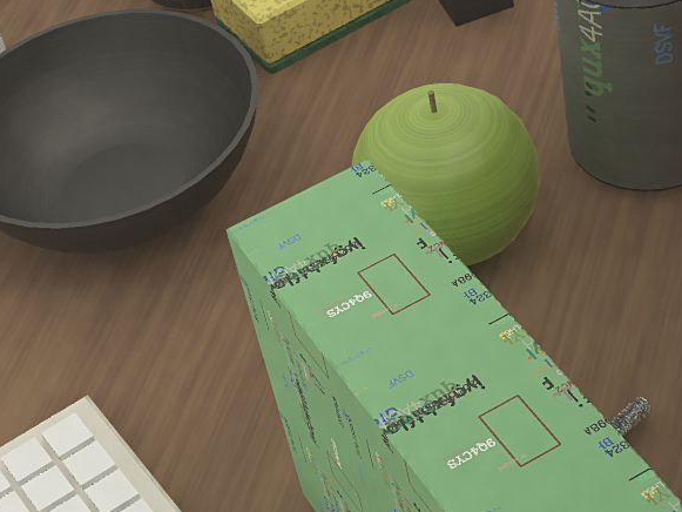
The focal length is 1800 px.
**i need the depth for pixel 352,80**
88.2 cm

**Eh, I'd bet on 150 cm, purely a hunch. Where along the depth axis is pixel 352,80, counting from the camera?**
88.2 cm

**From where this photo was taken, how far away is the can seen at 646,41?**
73 cm

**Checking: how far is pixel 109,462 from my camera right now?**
71.4 cm

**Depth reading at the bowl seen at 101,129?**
87.6 cm

